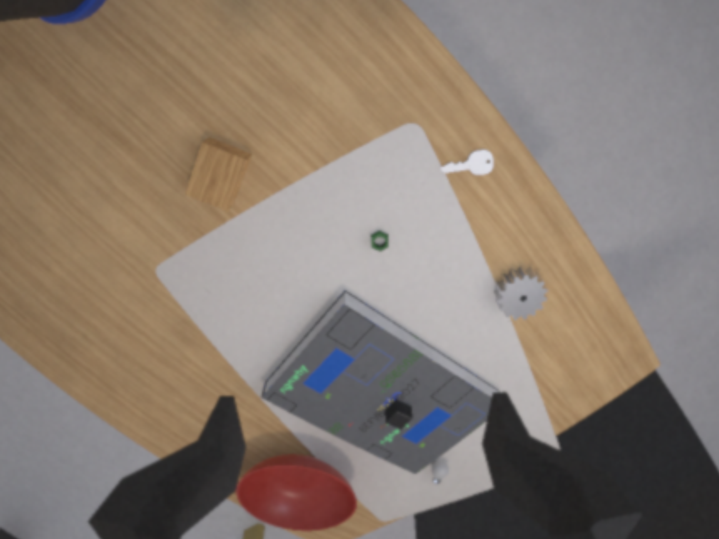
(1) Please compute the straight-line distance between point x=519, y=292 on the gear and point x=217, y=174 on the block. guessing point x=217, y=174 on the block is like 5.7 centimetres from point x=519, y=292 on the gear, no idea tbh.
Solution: I get 29.6 centimetres.
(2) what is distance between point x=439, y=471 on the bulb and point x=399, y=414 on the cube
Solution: The distance is about 15.4 centimetres.
